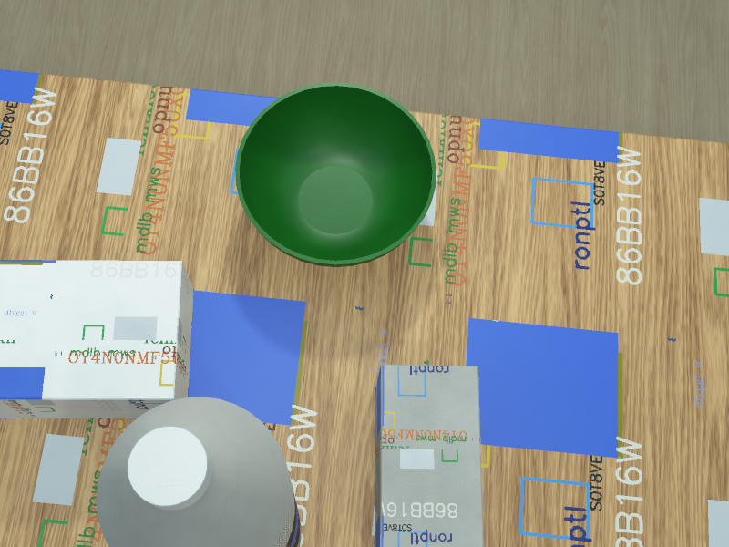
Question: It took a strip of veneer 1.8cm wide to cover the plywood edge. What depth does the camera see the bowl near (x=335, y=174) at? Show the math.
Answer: Actual size ≈ 14.1 cm
Endpoints: (268, 106), (403, 241)
Size in pixels = √((403 - 268)² + (241 - 106)²) = 191 px
Focal length ≈ 960 px
Depth = focal length × actual size / size in pixels = 960 × 14.1 / 191 = 70.9 cm
